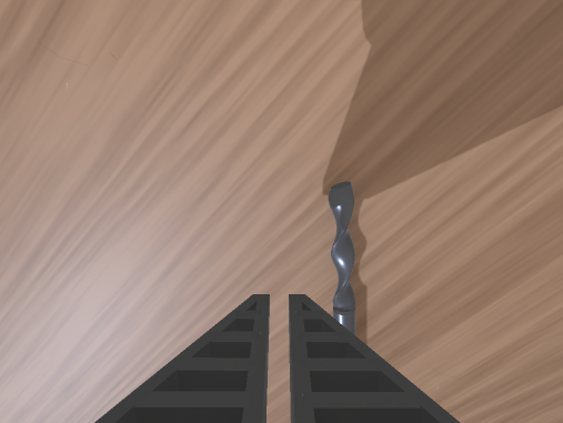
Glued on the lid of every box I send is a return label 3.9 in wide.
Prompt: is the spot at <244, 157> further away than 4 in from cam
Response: Yes

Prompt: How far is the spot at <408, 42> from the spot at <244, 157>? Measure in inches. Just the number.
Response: 2

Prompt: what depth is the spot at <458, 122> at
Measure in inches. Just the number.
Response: 5

